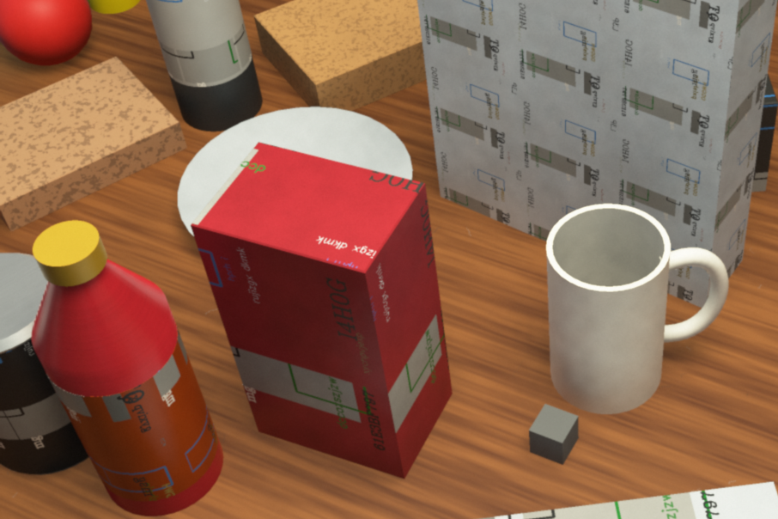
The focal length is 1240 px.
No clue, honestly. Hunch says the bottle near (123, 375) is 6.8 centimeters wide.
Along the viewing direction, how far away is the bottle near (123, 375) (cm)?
59.4 cm

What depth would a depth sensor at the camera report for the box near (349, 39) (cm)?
90.3 cm

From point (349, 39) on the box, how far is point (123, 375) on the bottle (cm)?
39.5 cm

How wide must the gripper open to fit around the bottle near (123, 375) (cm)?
6.5 cm

